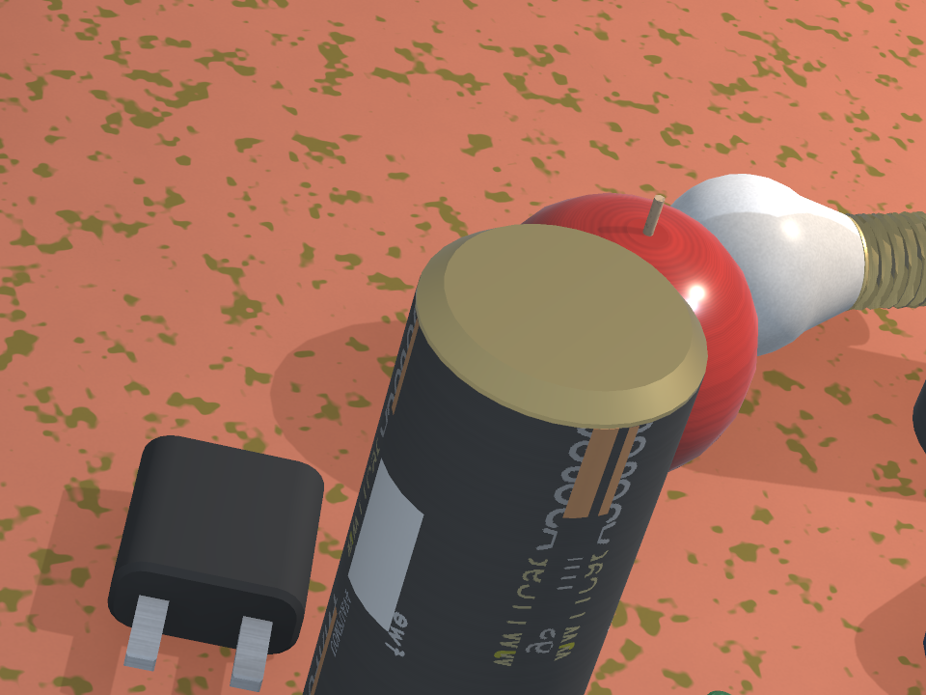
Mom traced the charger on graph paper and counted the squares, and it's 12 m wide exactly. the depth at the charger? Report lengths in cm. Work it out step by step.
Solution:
12 m can't be right, so I'll go by the picture.
Actual size: about 4.0 cm
Edges: (120, 544), (308, 582)
Size in pixels = sqrt((308 - 120)^2 + (582 - 544)^2) = 192 px
Focal length: about 2640 px
Depth = focal length * actual size / size in pixels = 2640 * 4.0 / 192 = 55.0 cm
